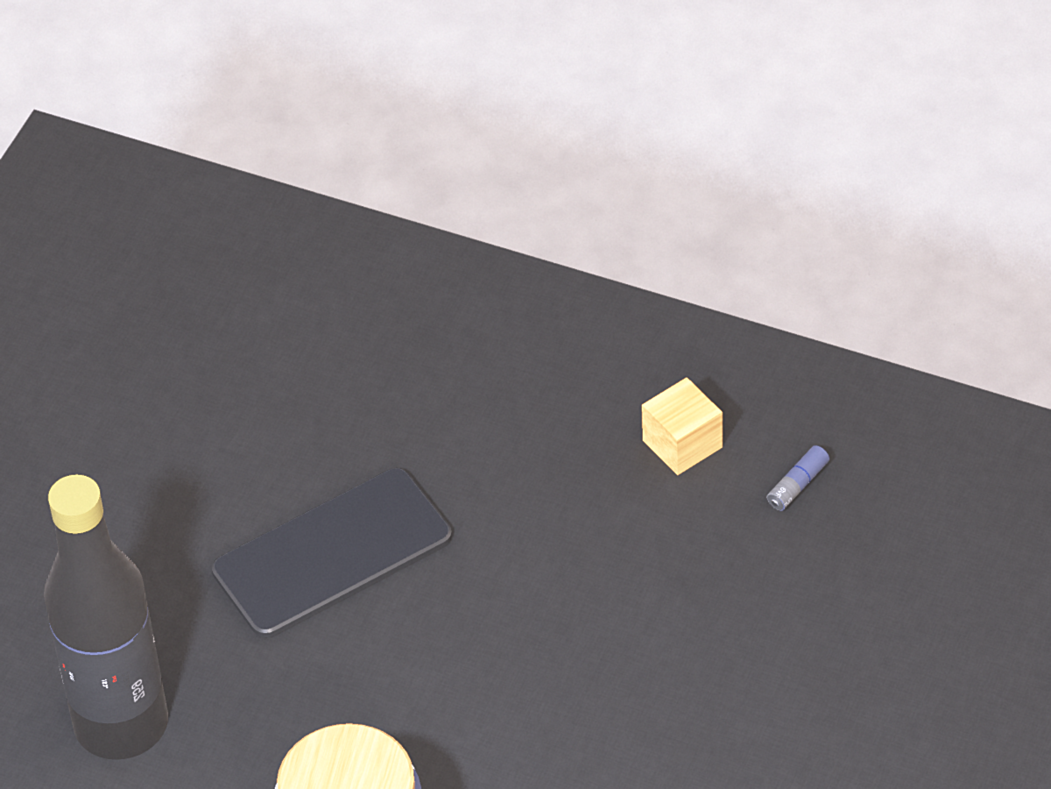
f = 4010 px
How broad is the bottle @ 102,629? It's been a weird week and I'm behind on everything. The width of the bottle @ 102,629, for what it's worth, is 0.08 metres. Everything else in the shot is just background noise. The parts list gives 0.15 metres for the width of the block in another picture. 0.08 metres.
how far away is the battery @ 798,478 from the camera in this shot ~3.52 metres.
